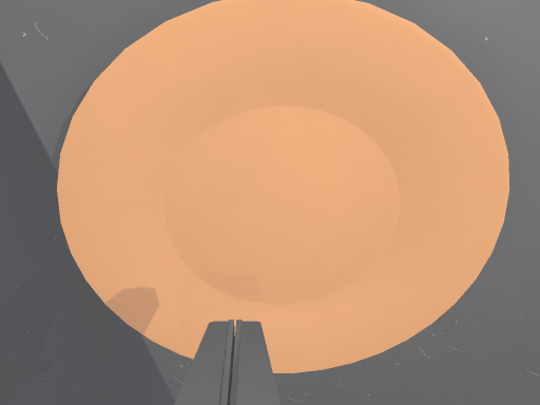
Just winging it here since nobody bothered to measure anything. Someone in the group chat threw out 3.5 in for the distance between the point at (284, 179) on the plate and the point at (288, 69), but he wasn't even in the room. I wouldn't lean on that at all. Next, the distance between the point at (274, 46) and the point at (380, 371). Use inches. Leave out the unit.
10.8
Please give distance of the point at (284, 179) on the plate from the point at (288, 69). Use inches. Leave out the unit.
2.5
